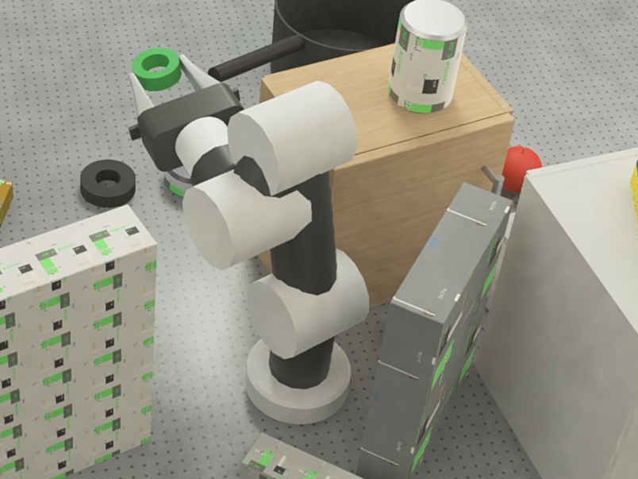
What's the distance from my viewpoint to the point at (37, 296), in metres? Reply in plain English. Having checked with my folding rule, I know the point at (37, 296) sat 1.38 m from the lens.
The camera is 1.38 m from the point at (37, 296).
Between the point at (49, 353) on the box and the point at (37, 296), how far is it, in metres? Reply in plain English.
Straight line: 0.09 m.
